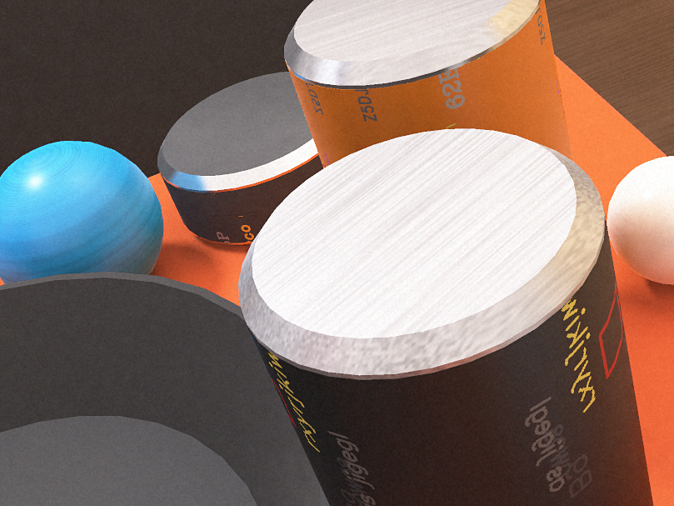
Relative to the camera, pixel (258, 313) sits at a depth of 17 centimeters.
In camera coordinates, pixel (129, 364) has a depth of 34 centimeters.
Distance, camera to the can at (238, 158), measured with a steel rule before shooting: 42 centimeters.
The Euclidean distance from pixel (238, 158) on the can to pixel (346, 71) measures 18 centimeters.
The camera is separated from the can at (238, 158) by 42 centimeters.
